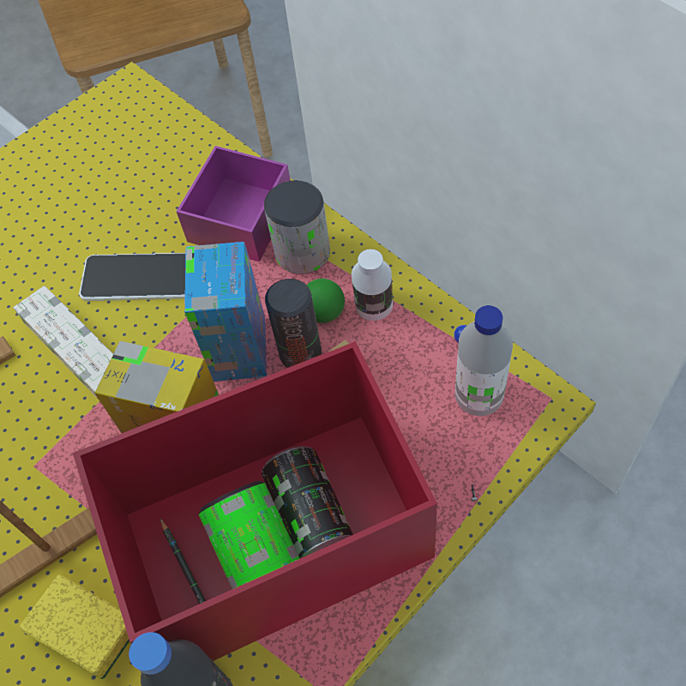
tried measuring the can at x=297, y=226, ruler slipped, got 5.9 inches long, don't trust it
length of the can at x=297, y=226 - 4.8 inches
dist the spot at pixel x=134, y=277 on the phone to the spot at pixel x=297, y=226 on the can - 9.6 inches
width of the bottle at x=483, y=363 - 2.3 inches
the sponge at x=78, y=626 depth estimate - 37.1 inches
